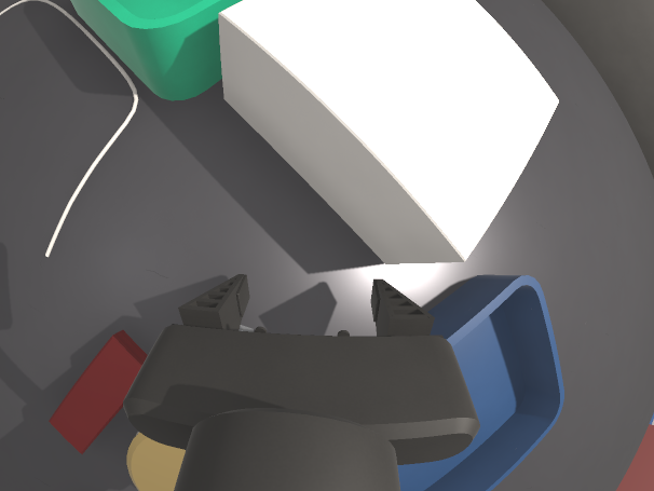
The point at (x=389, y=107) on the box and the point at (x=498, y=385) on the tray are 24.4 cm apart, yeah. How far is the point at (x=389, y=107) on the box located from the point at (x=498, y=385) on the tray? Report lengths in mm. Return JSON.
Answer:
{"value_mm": 244}
